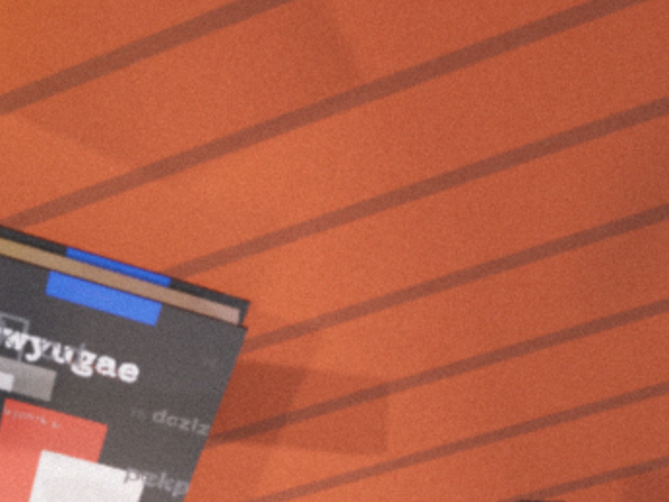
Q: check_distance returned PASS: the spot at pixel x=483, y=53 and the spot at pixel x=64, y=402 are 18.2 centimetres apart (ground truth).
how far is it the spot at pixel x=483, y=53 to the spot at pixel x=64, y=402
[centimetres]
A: 18.2
